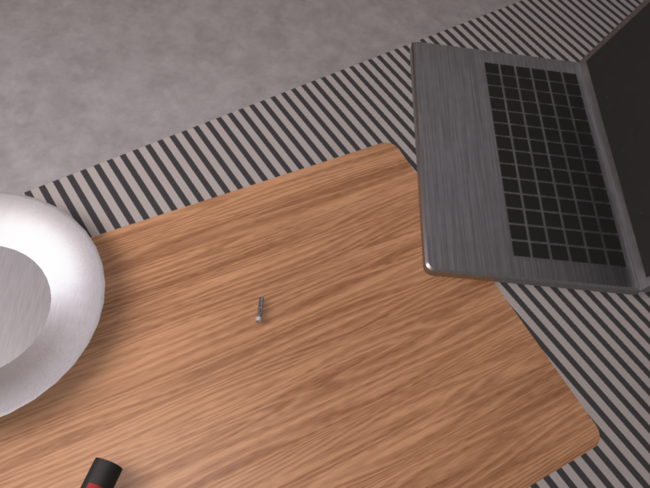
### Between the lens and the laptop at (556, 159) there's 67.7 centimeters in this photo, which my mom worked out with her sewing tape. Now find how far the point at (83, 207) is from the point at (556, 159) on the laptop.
Straight line: 47.7 centimeters.

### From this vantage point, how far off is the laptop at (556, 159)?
67.7 centimeters.

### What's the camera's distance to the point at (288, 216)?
Depth: 60.7 centimeters.

